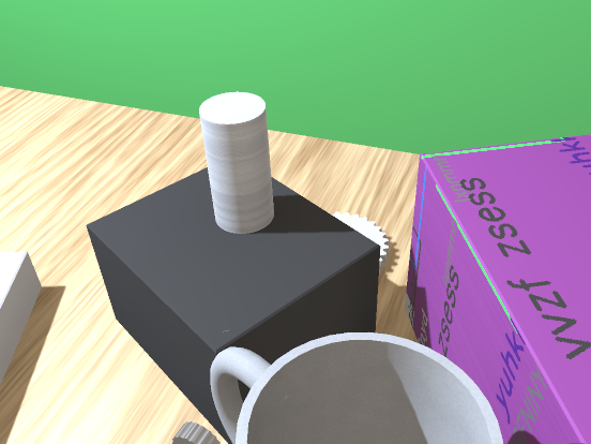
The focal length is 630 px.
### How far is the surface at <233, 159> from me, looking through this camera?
~26 centimeters

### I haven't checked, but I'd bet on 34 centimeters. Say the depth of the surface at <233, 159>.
~26 centimeters

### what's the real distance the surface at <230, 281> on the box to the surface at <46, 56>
~60 centimeters

